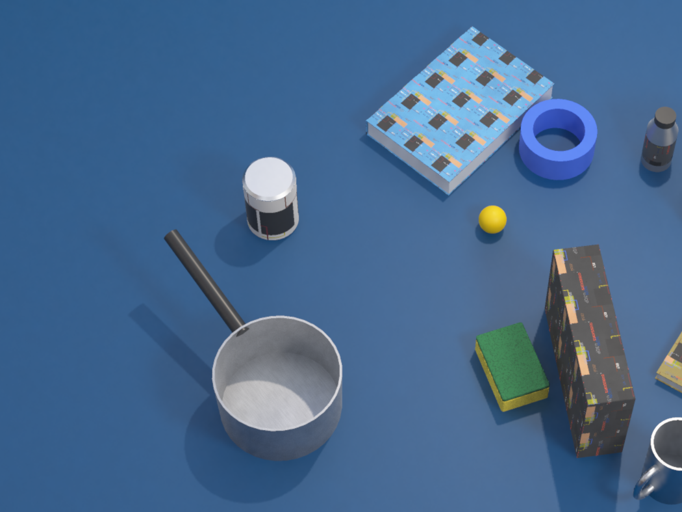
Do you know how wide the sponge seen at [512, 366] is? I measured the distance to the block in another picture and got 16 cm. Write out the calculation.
Distance ≈ 243.6 cm
Edge pixels: (487, 377), (537, 355)
Span in the image = sqrt((537 - 487)^2 + (377 - 355)^2) = 55 px
Focal length ≈ 1810 px
Actual span = distance * span in the image / focal length = 243.6 * 55 / 1810 = 7.4 cm
